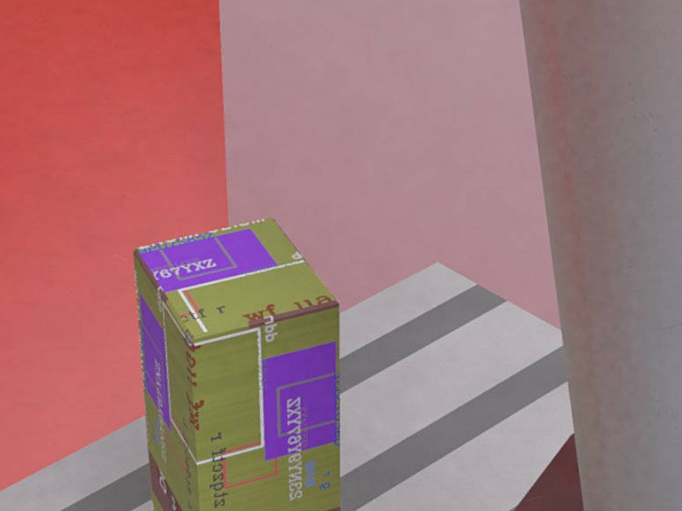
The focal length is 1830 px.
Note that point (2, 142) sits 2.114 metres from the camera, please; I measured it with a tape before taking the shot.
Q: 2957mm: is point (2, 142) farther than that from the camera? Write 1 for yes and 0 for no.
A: 0
